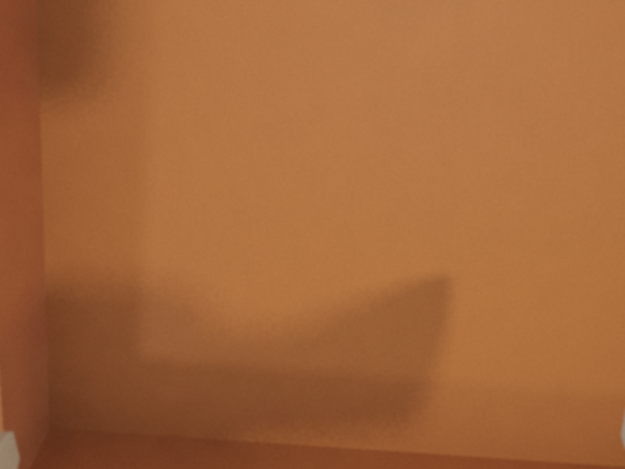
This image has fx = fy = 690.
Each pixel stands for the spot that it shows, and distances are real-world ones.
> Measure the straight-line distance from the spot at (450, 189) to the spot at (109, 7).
The distance is about 89 millimetres.
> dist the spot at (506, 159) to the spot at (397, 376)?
The distance is about 67 millimetres.
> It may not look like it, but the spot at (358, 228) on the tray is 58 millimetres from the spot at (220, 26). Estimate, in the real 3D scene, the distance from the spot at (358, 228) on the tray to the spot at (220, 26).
58 millimetres
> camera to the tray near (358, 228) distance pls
Depth: 174 millimetres.
